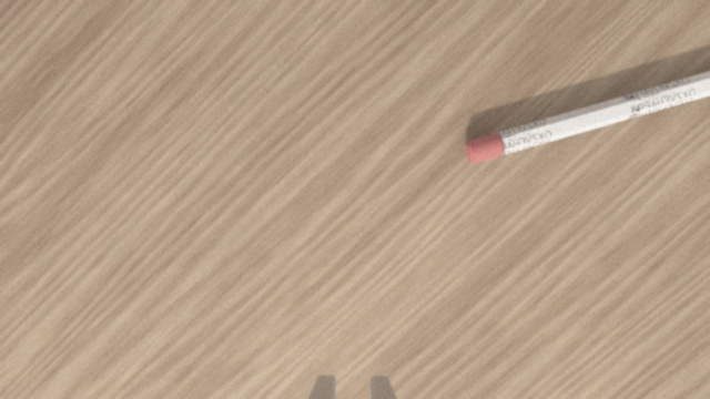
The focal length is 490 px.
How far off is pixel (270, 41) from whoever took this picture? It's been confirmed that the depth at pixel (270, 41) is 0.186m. 0.186m
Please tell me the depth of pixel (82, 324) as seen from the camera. 0.202m
